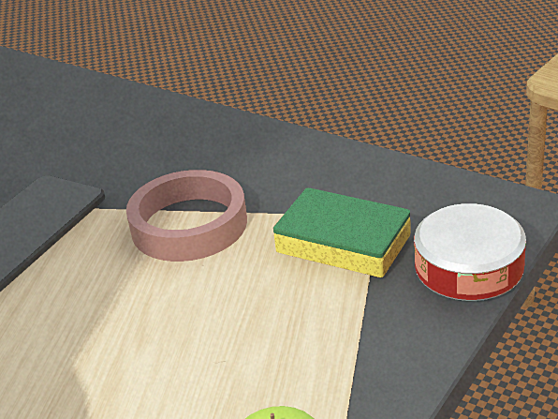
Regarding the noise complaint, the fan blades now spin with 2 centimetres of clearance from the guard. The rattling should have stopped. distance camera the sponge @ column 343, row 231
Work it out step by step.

Real size: about 10.0 cm
Endpoints: (280, 218), (402, 245)
Apparent size = sqrt((402 - 280)^2 + (245 - 218)^2) = 125 px
Focal length: about 970 px
Distance = focal length * real size / apparent size = 970 * 10.0 / 125 = 77.6 cm
